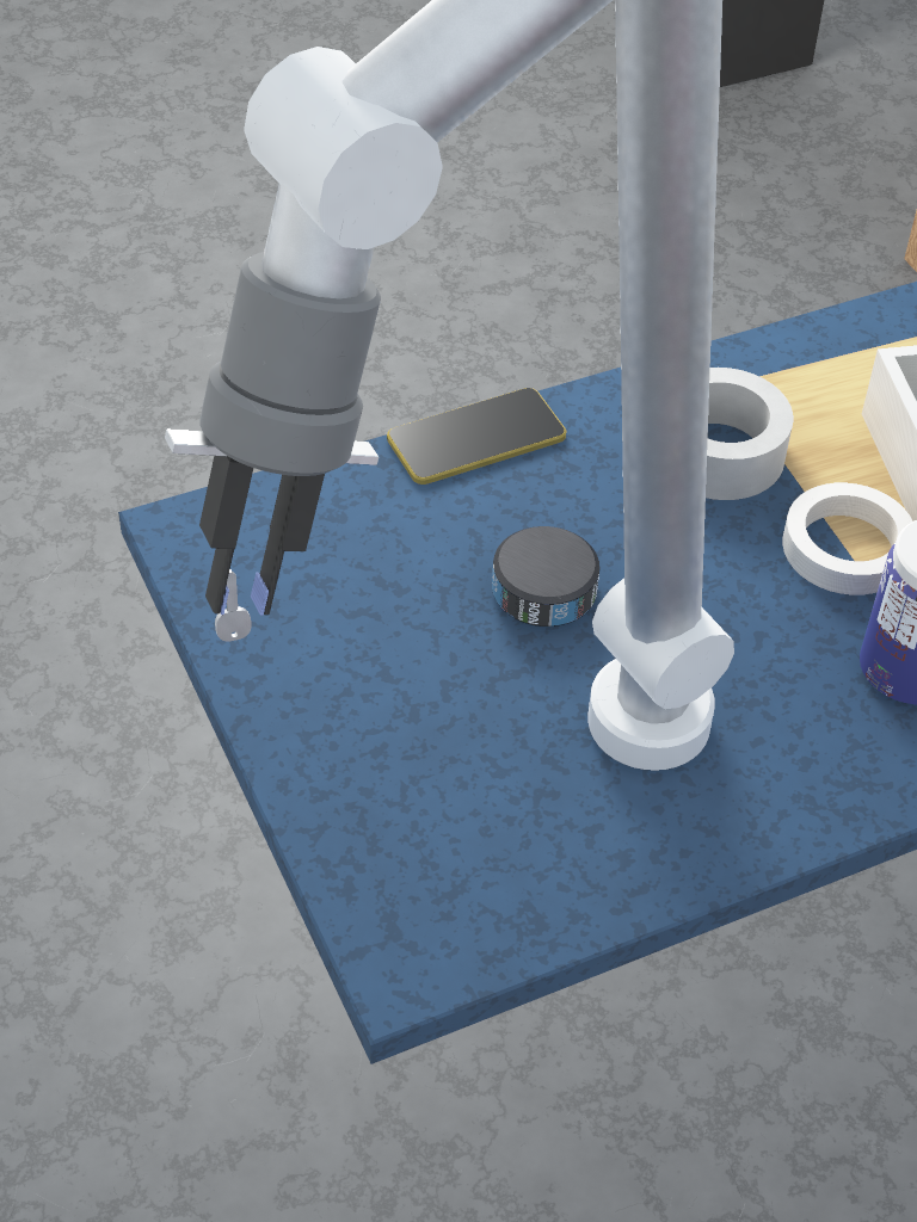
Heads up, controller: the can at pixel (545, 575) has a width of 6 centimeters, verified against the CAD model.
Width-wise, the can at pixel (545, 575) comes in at 6 centimeters.
